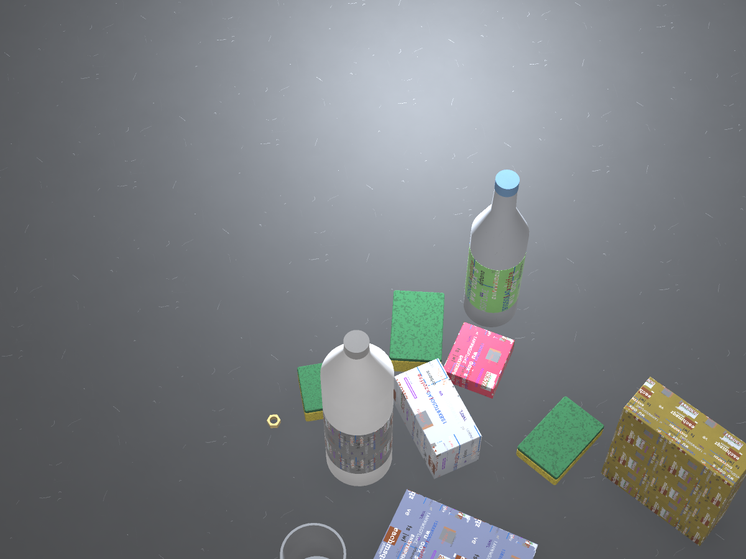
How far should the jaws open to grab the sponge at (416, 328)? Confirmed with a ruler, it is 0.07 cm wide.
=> I think there's been a mix-up: it looks like 0.07 m, not 0.07 cm.
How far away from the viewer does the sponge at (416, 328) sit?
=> 1.87 m
